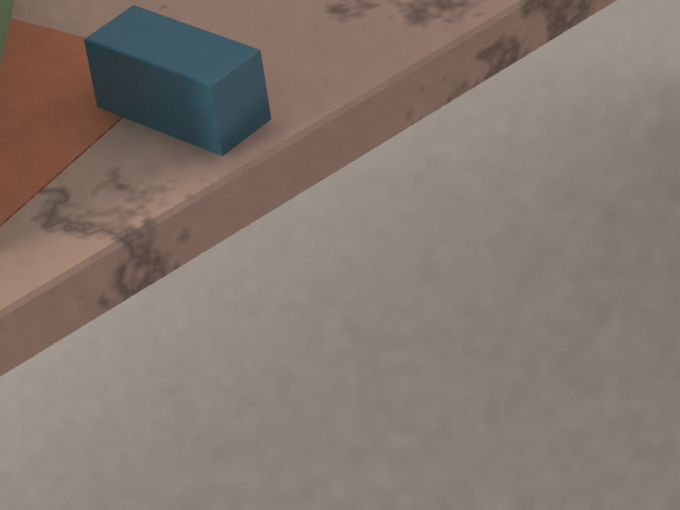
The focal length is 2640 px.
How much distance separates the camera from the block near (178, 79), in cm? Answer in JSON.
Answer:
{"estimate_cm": 106.7}
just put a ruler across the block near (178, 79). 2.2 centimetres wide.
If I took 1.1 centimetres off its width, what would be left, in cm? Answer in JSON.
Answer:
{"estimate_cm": 1.1}
